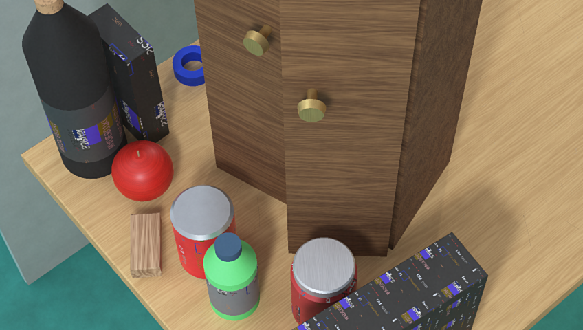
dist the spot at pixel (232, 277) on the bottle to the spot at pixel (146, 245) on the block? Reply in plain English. Taking depth into account, the spot at pixel (232, 277) on the bottle and the spot at pixel (146, 245) on the block are 0.16m apart.
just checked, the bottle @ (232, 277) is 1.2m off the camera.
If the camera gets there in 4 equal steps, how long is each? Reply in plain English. That comes to 0.3m.
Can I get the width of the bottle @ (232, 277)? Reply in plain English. In reality, the bottle @ (232, 277) is 0.06m wide.
